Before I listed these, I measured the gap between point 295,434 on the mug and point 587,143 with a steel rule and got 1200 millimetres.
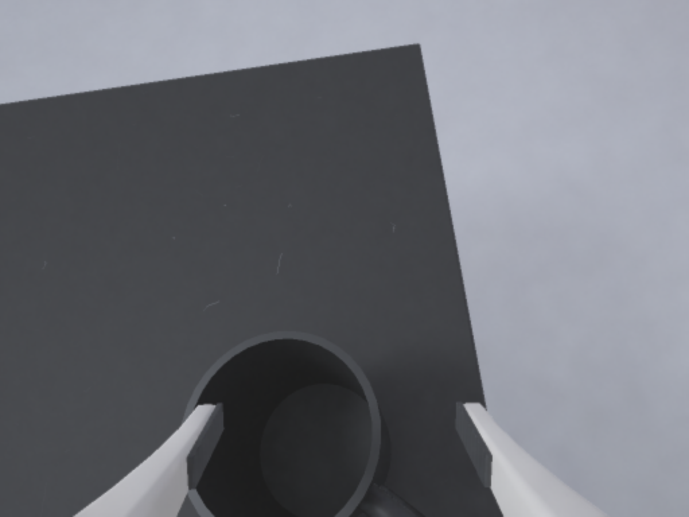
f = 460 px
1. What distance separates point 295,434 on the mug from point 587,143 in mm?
Straight line: 1200 mm.
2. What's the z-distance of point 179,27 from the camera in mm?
1582 mm from the camera.
